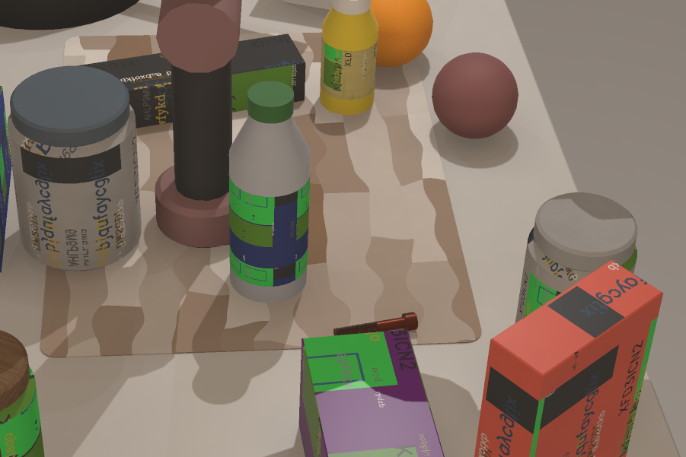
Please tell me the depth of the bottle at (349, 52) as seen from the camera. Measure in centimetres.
121.3
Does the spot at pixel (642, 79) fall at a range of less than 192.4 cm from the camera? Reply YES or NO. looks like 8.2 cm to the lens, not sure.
NO.
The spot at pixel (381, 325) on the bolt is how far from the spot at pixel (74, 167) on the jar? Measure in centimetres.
23.1
